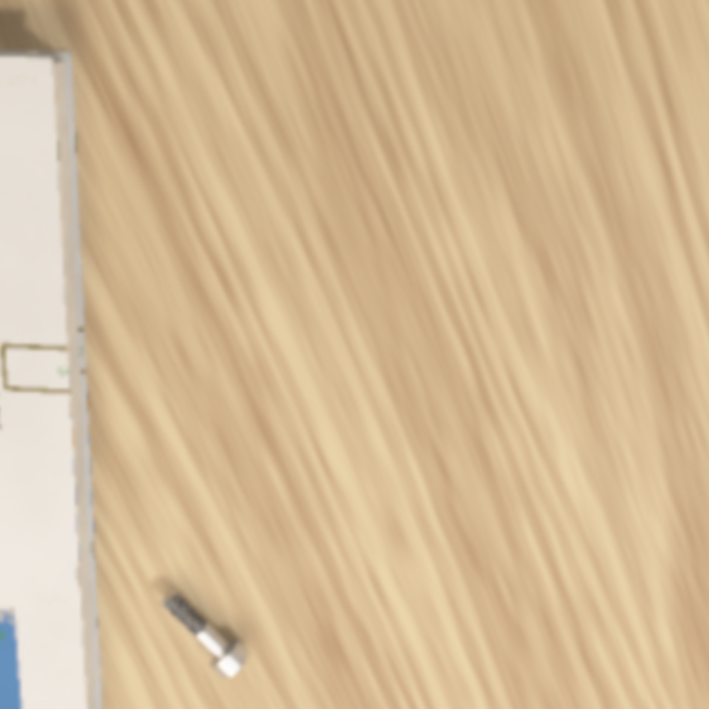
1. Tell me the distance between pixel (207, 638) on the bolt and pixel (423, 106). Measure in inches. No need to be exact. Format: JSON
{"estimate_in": 6}
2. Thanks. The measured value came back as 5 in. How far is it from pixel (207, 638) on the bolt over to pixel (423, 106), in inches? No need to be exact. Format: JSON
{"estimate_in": 5}
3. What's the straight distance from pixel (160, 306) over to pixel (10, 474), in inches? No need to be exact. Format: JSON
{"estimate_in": 2}
